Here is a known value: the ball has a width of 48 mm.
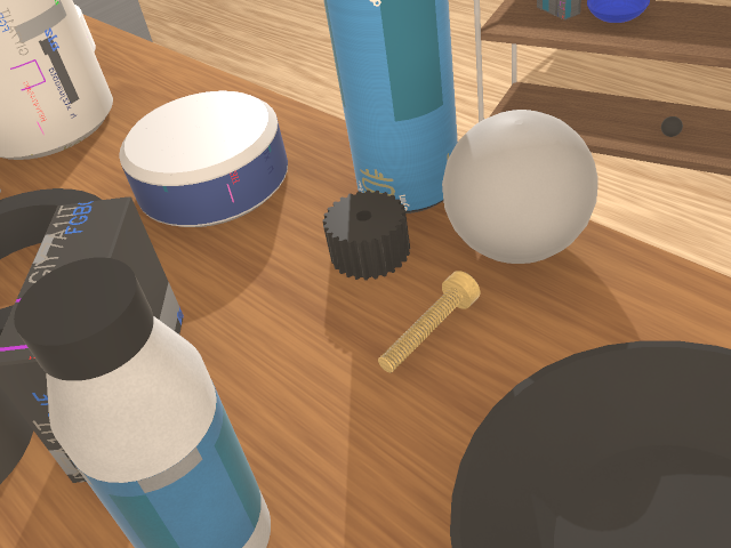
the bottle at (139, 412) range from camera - 146 mm
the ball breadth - 48 mm
